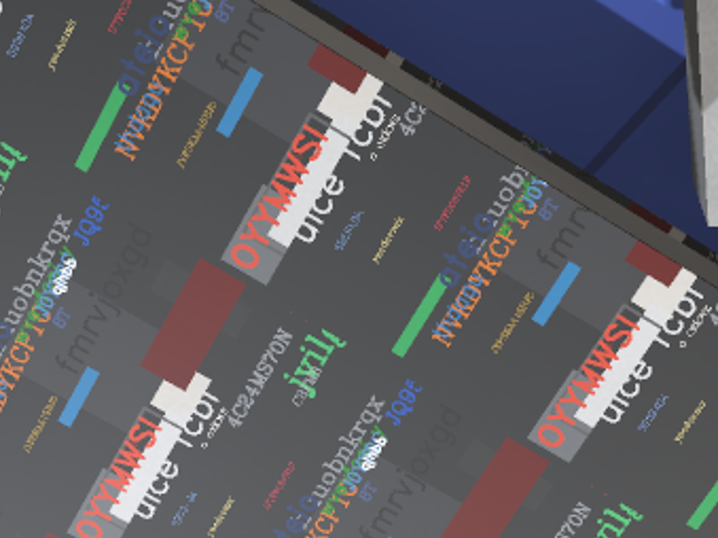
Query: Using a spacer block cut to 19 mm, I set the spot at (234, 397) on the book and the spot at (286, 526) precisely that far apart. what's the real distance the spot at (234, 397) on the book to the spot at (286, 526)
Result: 19 mm
